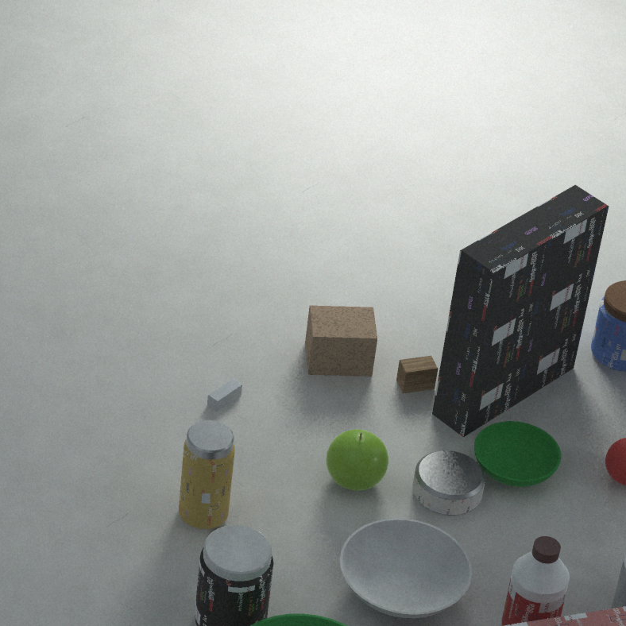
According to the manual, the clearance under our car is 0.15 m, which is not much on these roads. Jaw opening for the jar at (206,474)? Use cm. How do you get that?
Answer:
Depth ~ 290.6 cm
Edges: (182, 472), (231, 476)
Size in the image = sqrt((231 - 182)**2 + (476 - 472)**2) = 49 px
Focal length ~ 2470 px
Real size = depth * size in the image / focal length = 290.6 * 49 / 2470 = 5.8 cm
